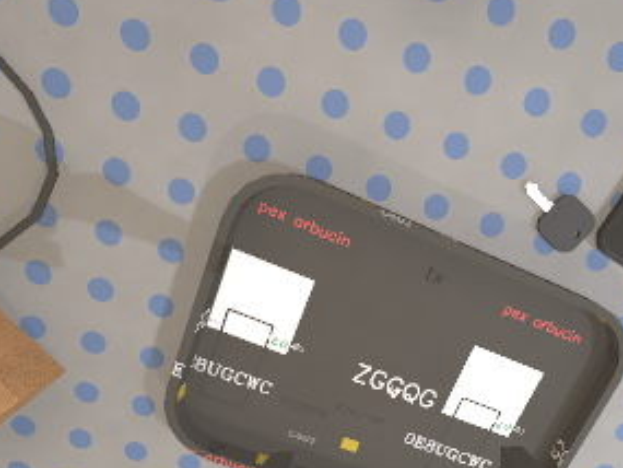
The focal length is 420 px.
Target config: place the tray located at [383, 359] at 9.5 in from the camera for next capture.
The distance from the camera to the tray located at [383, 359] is 9.7 in.
